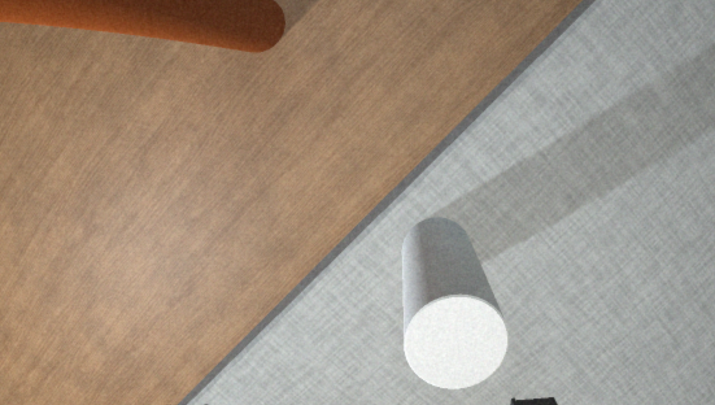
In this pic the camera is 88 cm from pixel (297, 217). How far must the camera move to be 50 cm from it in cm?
Going by the figure you gave, it's 38 cm.
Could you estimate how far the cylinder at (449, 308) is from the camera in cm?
That's 13.8 cm.
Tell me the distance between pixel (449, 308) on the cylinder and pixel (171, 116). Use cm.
80.4 cm
